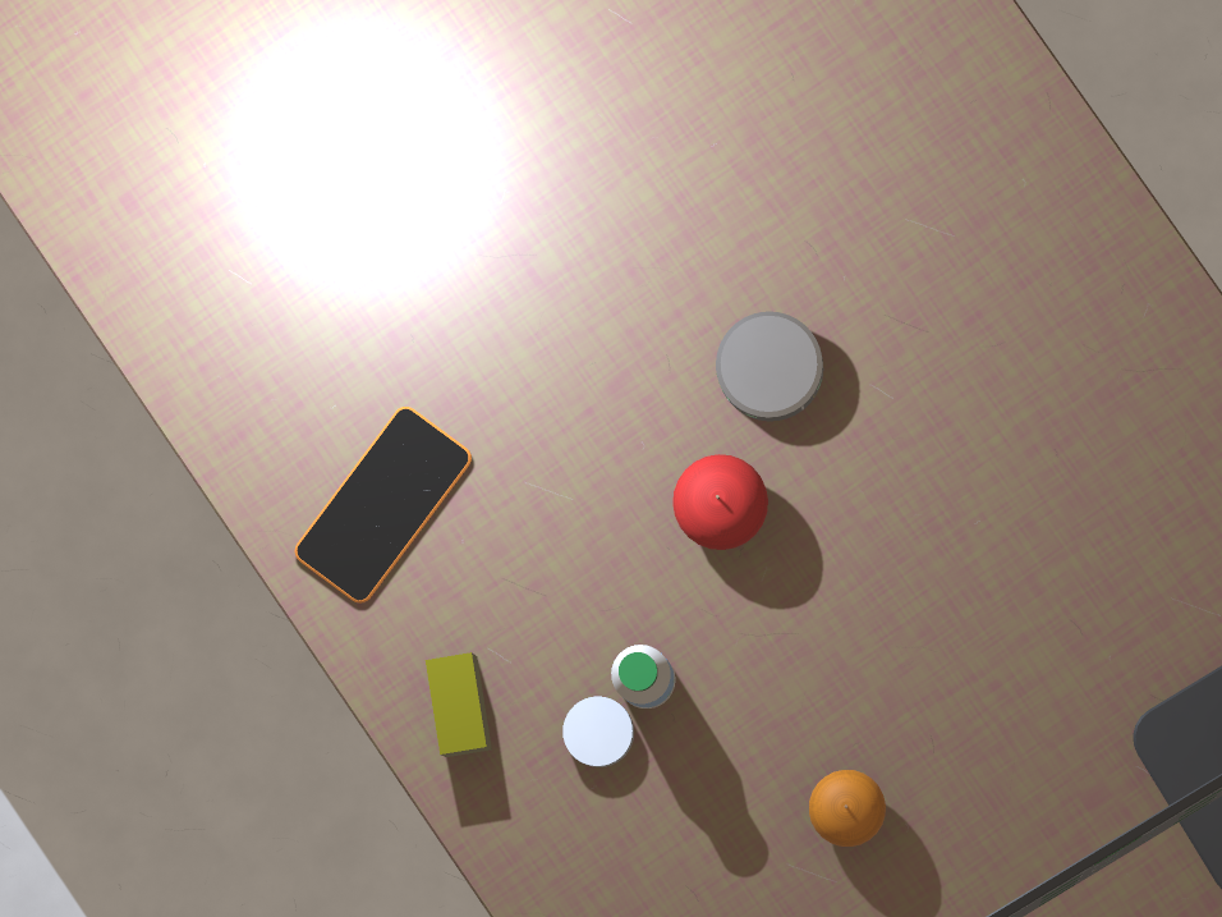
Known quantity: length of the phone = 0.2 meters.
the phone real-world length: 0.2 meters
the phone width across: 0.1 meters
